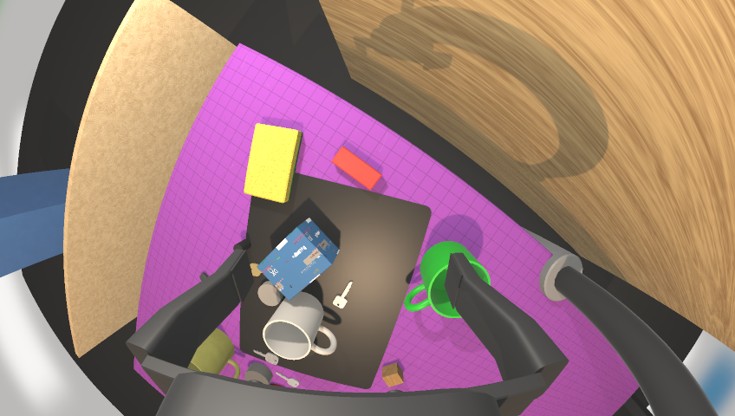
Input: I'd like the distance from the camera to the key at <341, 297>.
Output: ~412 mm
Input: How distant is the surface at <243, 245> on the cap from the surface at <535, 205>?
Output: ~1120 mm
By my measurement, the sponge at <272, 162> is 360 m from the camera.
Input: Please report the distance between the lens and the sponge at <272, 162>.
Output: Roughly 361 mm. The 360 m figure must have the wrong number or unit.
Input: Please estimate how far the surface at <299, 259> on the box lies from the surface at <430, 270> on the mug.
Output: ~172 mm
